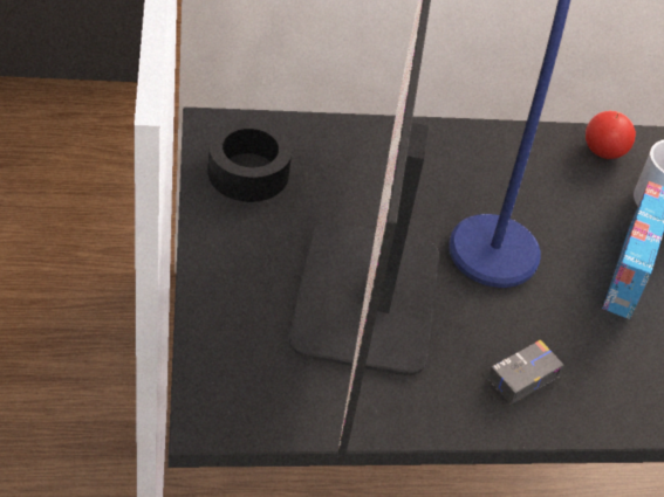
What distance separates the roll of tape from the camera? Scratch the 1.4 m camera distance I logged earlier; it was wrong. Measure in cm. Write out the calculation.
Actual size ≈ 10.8 cm
Endpoints: (208, 158), (290, 163)
Size in pixels = √((290 - 208)² + (163 - 158)²) = 82 px
Focal length ≈ 1170 px
Distance = focal length · actual size / size in pixels = 1170 · 10.8 / 82 = 154.1 cm
